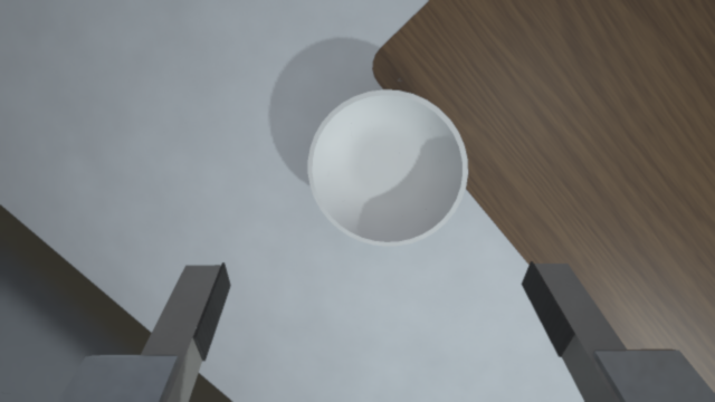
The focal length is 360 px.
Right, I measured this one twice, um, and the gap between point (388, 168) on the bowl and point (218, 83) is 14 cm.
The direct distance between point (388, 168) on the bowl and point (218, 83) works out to 14 cm.
